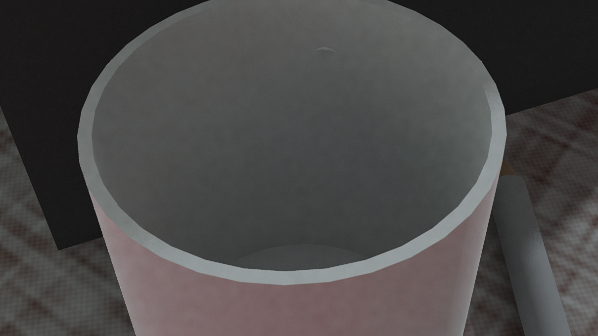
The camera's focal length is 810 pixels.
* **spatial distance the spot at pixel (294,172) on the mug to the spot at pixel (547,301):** 3.5 in
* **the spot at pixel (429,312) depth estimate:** 6.7 in
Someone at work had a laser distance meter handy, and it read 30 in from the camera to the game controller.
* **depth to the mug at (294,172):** 10 in
